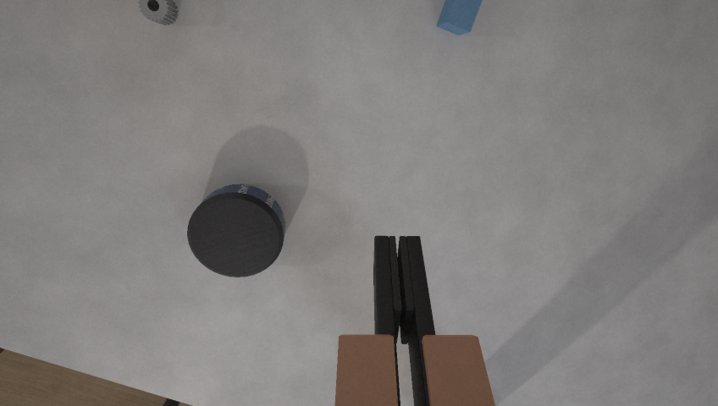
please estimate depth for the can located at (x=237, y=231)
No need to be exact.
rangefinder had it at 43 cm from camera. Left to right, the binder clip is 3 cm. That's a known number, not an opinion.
43 cm
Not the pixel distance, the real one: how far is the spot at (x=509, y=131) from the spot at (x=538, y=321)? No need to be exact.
34 cm
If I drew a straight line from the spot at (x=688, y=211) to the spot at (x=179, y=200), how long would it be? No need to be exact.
78 cm
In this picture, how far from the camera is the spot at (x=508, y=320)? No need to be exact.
60 cm
